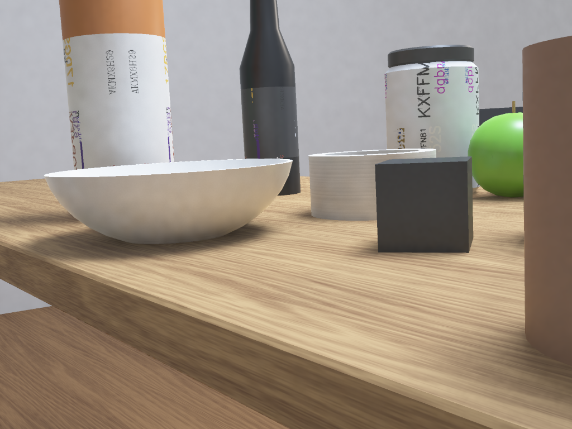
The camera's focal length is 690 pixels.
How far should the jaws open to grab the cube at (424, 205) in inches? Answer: 2 inches
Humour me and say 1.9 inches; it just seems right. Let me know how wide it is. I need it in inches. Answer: 2 inches
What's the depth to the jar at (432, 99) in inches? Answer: 24.7 inches
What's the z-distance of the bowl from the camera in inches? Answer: 15.9 inches
